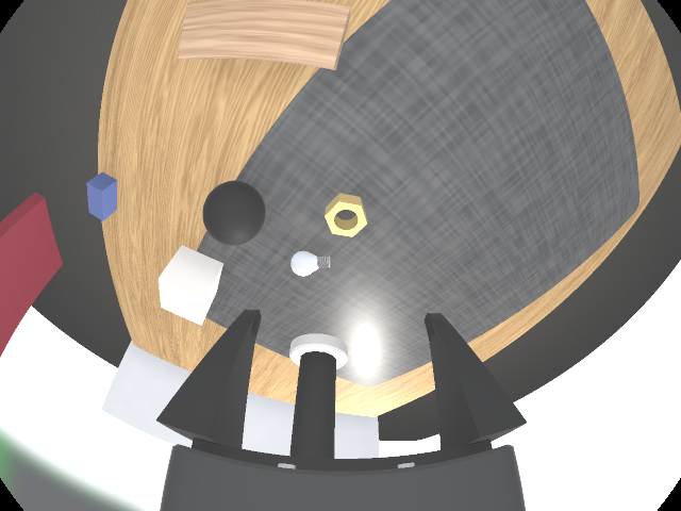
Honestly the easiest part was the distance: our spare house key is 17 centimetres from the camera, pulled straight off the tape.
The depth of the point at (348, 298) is 30 centimetres.
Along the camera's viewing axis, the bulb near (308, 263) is 23.9 centimetres out.
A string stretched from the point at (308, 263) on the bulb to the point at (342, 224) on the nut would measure 5 centimetres.
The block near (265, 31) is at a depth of 10.5 centimetres.
